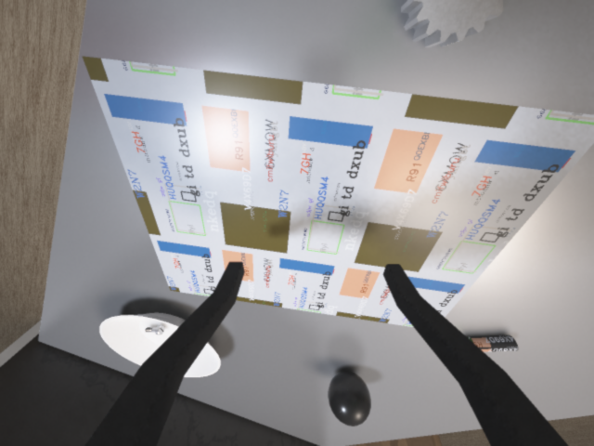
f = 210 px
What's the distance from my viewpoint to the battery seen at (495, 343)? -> 21.2 cm
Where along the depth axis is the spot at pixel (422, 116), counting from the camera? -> 11.9 cm
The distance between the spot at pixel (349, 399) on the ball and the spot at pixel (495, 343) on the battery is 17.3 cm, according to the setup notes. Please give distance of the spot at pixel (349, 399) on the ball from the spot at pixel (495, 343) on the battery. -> 17.3 cm
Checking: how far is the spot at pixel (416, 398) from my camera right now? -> 32.7 cm
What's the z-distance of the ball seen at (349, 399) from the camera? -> 25.7 cm
